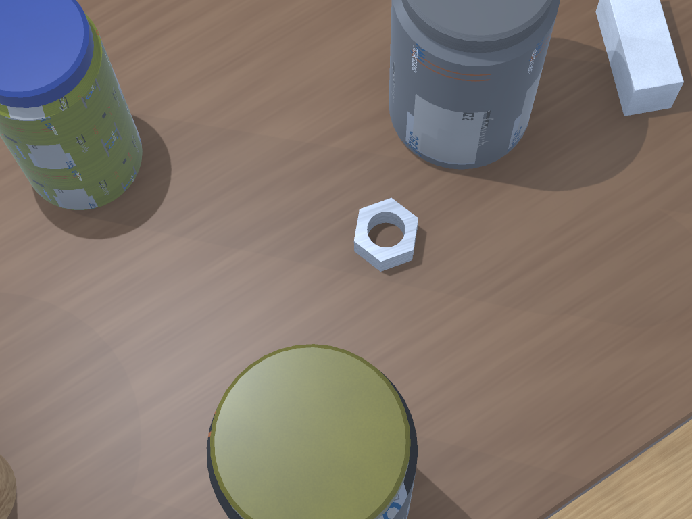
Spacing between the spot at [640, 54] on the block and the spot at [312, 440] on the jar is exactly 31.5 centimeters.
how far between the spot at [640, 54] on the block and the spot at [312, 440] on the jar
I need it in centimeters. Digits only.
31.5
